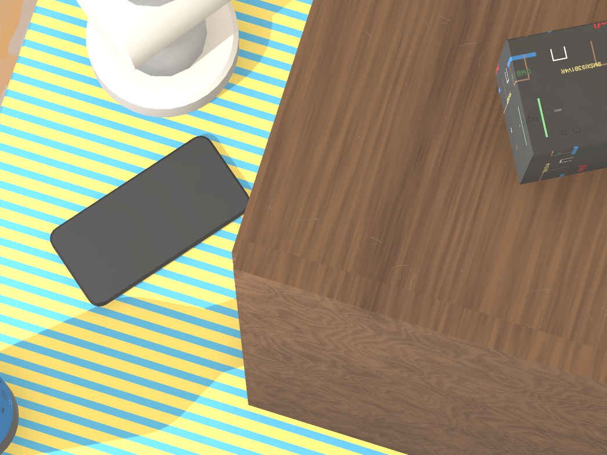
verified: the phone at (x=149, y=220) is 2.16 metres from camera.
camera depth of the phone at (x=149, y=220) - 2.16 metres
